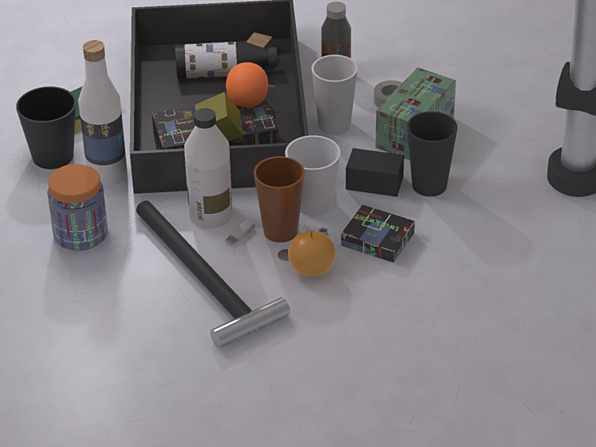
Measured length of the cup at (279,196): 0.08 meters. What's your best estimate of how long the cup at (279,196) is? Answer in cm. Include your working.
Physical size = 8.0 cm (your figure)
So the length is 8.0 cm.
